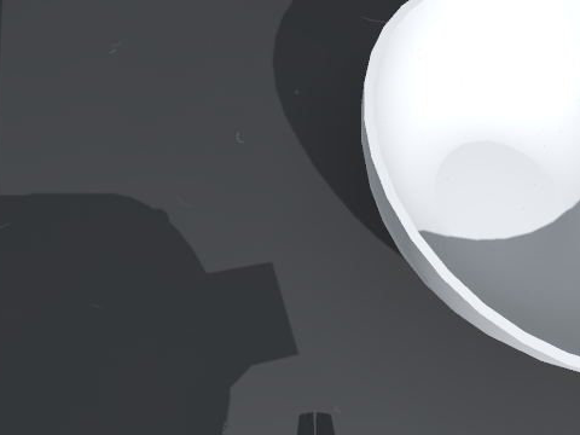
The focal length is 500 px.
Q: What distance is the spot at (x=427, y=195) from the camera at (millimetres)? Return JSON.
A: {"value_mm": 187}
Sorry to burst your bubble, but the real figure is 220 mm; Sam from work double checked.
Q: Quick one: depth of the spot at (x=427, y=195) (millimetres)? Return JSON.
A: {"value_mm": 220}
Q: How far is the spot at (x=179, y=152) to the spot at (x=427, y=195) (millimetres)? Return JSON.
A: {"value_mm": 109}
